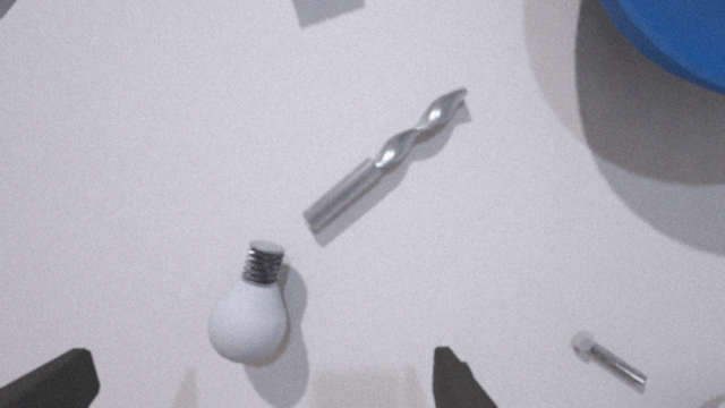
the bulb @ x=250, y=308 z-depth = 158 mm
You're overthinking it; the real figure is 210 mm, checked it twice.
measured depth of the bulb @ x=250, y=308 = 210 mm
